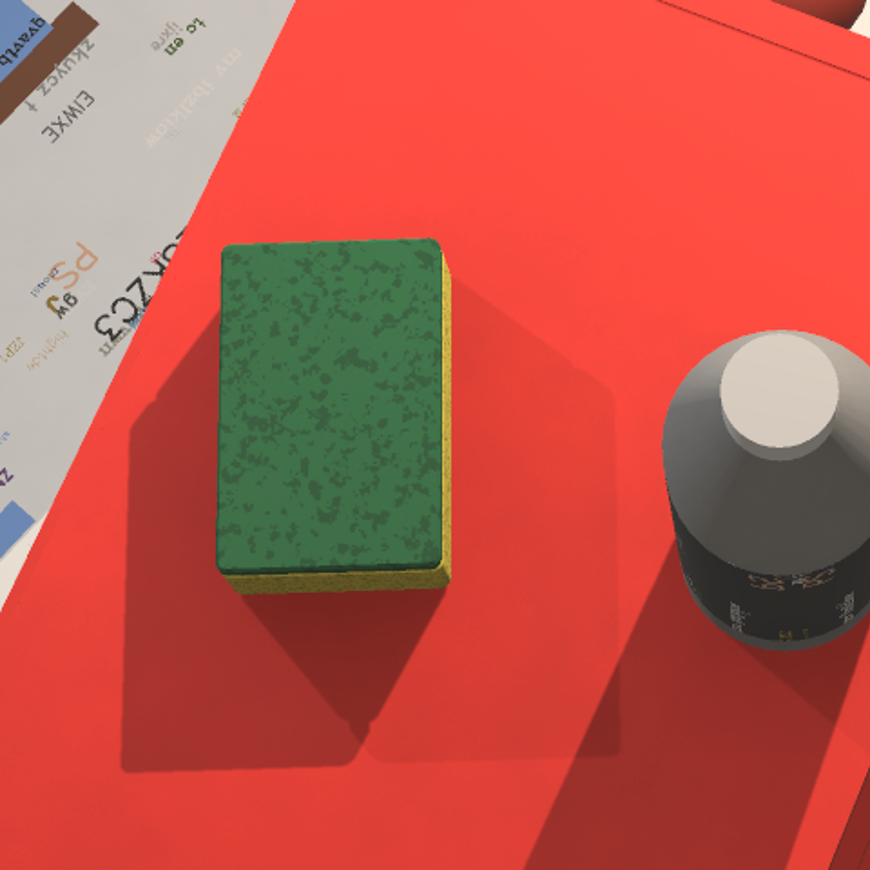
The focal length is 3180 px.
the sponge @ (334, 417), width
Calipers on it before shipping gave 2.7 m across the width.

About 2.7 in, going by the photo. Is 2.7 m a typo?

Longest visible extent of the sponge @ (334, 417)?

4.2 in

